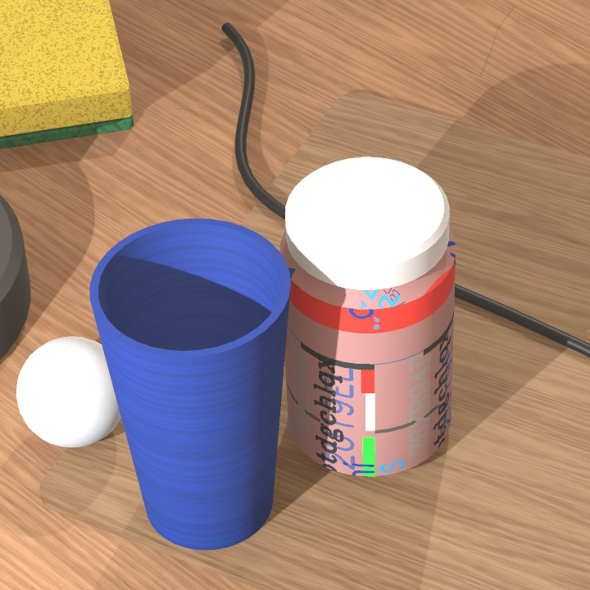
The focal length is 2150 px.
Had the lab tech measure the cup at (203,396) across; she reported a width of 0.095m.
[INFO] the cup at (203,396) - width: 0.095m
